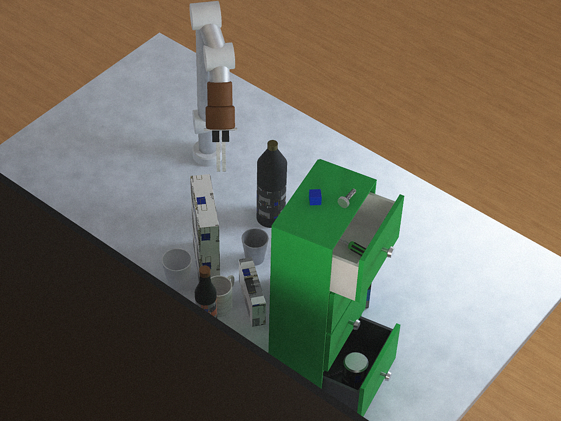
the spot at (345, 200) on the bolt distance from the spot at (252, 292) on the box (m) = 0.65
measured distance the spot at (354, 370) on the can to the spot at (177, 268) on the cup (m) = 0.66
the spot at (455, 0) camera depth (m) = 5.92
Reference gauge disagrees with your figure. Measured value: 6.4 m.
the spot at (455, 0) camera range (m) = 6.4
